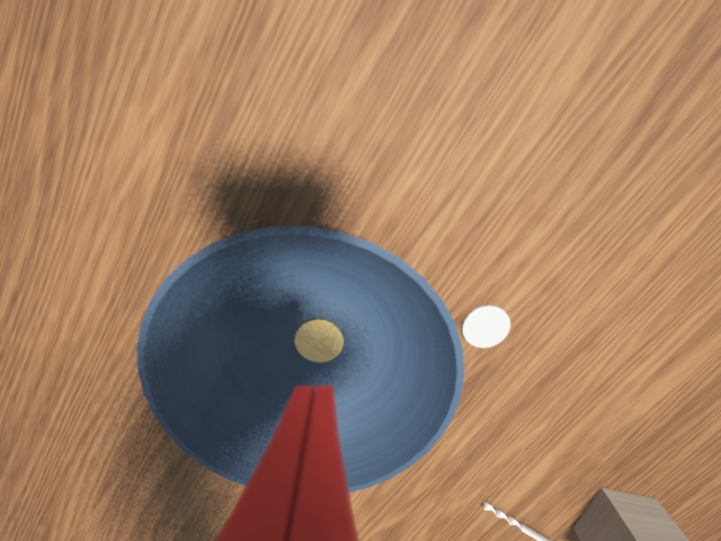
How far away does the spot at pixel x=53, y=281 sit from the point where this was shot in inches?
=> 6.7 inches
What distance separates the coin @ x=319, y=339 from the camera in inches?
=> 6.9 inches
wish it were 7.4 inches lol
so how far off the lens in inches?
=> 6.9 inches
